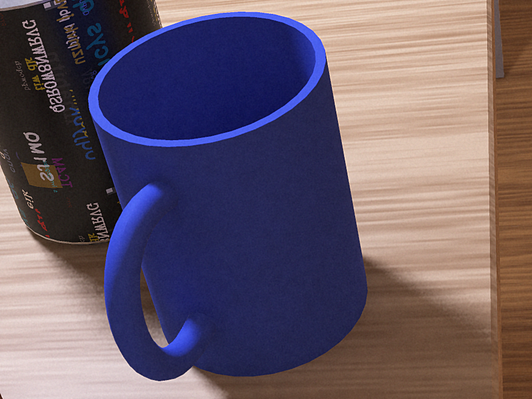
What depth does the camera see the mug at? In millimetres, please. Its depth is about 345 mm.
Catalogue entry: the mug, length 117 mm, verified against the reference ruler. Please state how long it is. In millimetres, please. 117 mm.
